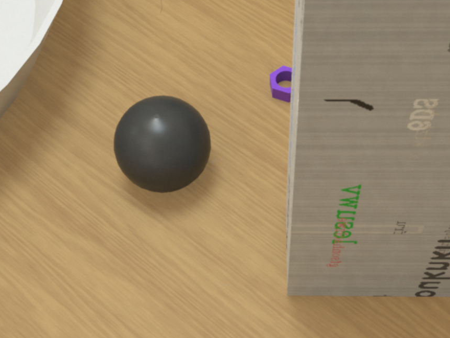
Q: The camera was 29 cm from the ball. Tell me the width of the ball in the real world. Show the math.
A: Depth ≈ 29.0 cm (as stated)
Edges: (128, 178), (196, 110)
Size in pixels = √((196 − 128)² + (178 − 110)²) = 96 px
Focal length ≈ 780 px
Actual size = depth × size in pixels ÷ focal length = 29.0 × 96 ÷ 780 = 3.6 cm
